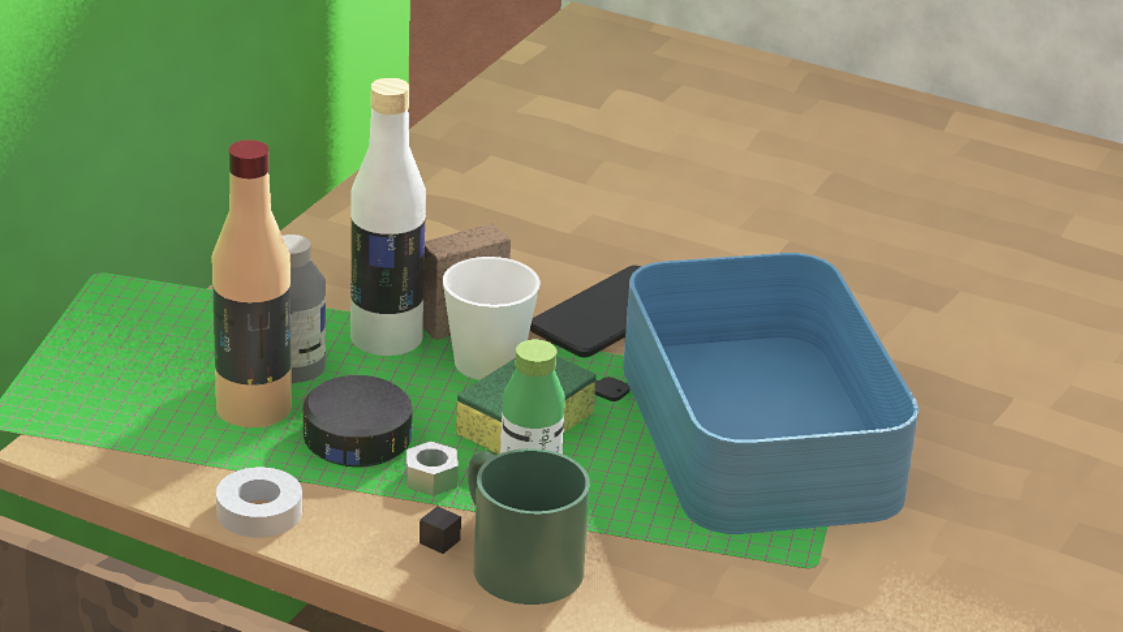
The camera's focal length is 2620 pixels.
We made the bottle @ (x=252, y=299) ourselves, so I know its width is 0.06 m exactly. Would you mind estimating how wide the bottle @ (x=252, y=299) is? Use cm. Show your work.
Actual span: about 6.0 cm, as given
Answer: 6.0 cm
